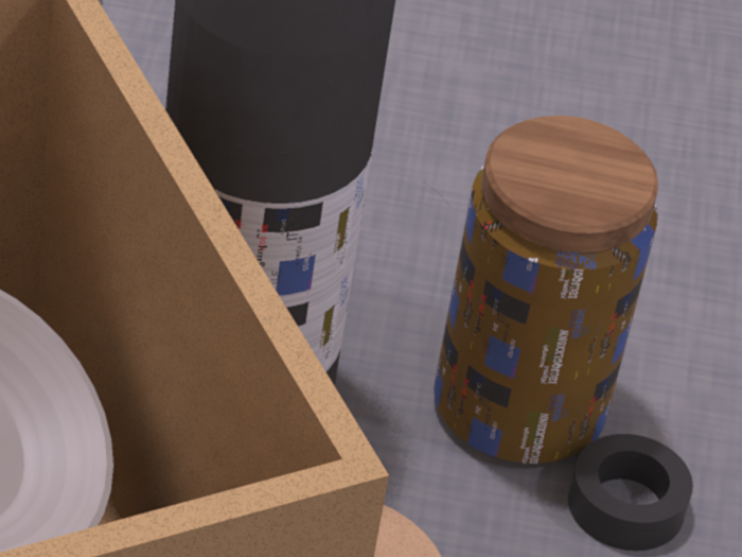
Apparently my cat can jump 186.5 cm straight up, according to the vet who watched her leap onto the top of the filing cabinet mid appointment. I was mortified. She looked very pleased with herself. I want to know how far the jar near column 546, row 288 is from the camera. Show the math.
Real size ≈ 15.9 cm
Edge pixels: (501, 458), (586, 119)
Size in pixels = √((586 - 501)² + (458 - 119)²) = 349 px
Focal length ≈ 2810 px
Depth = focal length × real size / size in pixels = 2810 × 15.9 / 349 = 128.0 cm
